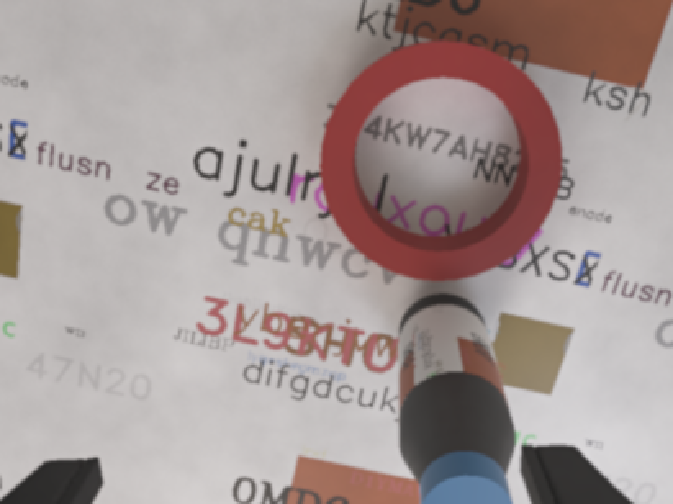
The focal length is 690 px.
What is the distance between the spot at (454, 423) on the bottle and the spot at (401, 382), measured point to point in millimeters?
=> Straight line: 49mm.
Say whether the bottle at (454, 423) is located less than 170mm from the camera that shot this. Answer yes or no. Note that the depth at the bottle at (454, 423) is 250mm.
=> No
